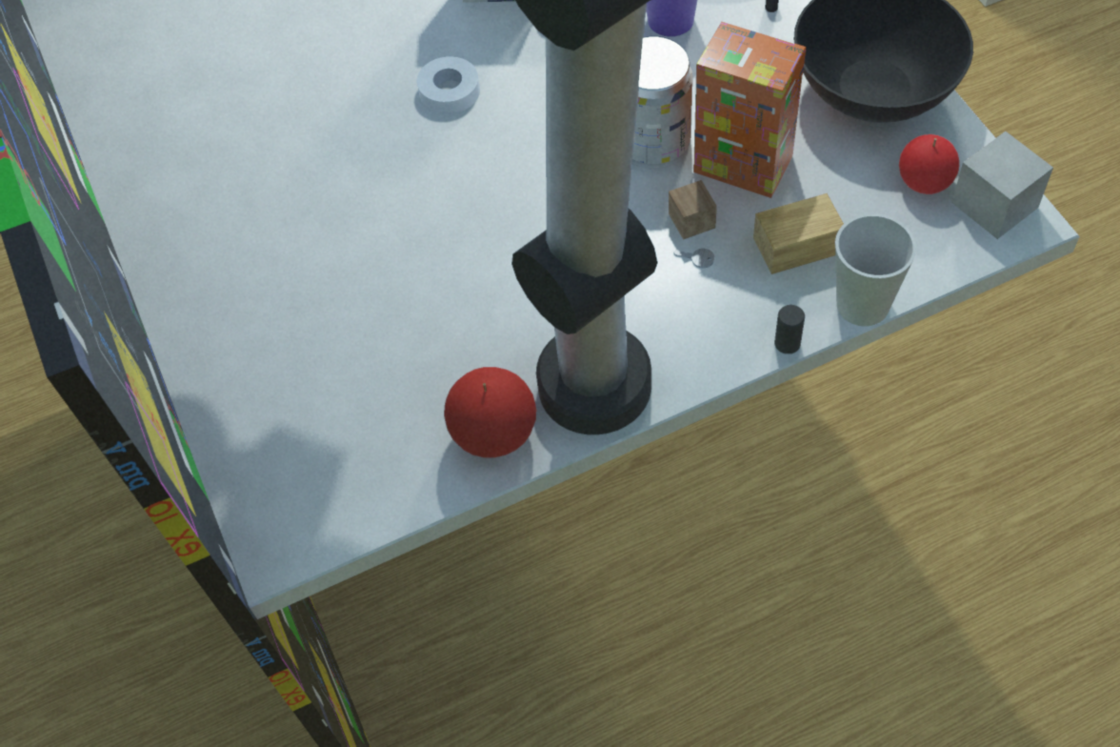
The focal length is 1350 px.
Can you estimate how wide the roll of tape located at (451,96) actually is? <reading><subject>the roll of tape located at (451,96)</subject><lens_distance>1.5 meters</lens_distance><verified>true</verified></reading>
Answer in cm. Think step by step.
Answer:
Distance = 150.0 cm (from the question)
Opposite edges: (417, 85), (479, 85)
Span in pixels = 479 − 417 = 62 px
Actual span = distance × span in pixels ÷ focal length = 150.0 × 62 ÷ 1350 = 6.9 cm
